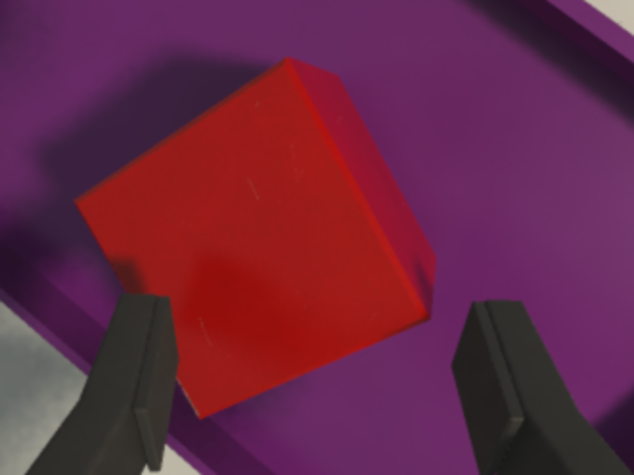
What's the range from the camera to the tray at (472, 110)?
Roughly 174 mm from the viewpoint.

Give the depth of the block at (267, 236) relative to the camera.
Estimated at 128 mm.

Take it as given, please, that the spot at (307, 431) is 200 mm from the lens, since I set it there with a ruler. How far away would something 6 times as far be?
Going by the figure you gave, it's 1200 mm.

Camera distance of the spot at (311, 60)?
The camera is 177 mm from the spot at (311, 60).

